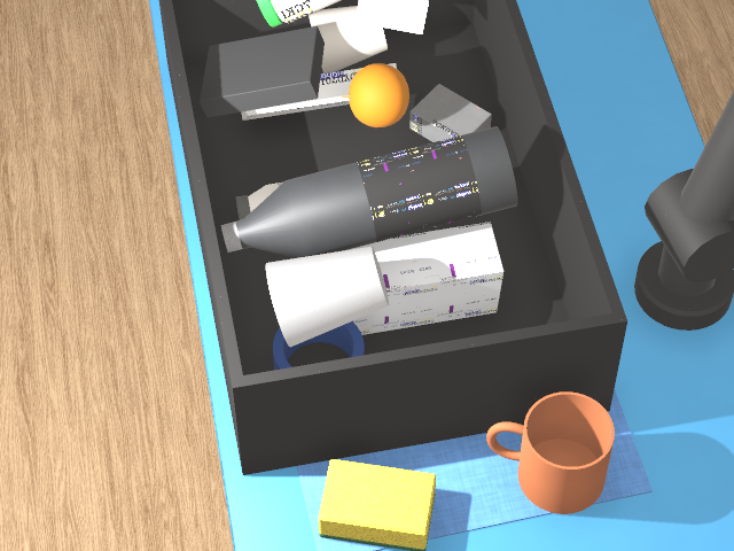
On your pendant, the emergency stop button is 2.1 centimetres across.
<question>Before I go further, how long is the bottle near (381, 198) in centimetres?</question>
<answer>31 centimeters</answer>
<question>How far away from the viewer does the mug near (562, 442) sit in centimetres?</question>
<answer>192 centimeters</answer>
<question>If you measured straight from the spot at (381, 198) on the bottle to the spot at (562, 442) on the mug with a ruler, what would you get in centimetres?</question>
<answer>32 centimeters</answer>
